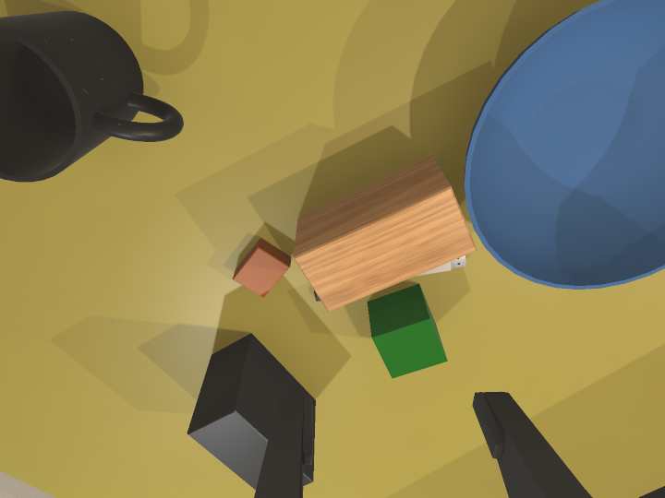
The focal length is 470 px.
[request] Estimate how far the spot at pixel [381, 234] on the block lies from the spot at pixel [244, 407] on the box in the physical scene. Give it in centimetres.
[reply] 16.2 cm
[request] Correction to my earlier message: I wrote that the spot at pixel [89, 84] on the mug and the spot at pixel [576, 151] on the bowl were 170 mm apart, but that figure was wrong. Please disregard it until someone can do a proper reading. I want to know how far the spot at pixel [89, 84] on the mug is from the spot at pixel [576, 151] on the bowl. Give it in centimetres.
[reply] 29.7 cm
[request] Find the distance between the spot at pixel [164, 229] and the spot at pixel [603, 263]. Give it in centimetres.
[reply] 31.2 cm
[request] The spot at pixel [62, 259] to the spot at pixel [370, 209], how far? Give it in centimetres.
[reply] 24.2 cm
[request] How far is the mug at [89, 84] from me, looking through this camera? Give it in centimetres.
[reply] 22.8 cm
